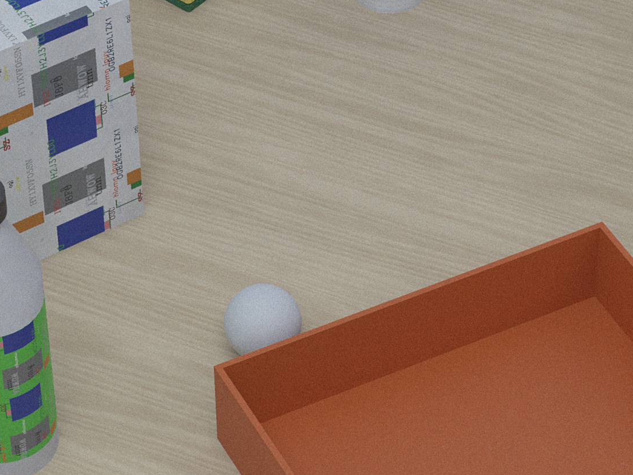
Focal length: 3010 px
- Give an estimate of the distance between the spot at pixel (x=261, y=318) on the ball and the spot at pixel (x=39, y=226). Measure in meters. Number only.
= 0.15
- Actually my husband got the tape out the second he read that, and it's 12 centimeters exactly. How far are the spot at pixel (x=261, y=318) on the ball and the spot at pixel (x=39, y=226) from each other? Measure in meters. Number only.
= 0.12
